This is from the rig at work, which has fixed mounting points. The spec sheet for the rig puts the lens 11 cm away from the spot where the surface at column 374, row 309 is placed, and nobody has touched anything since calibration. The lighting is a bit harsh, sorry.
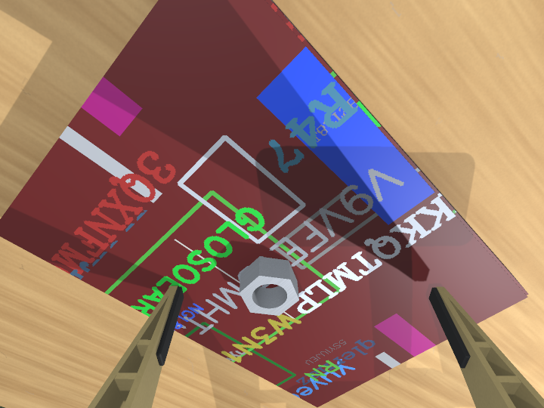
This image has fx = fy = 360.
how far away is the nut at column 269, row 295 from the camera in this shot 10.1 cm
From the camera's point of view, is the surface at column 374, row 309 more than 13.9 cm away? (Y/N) N
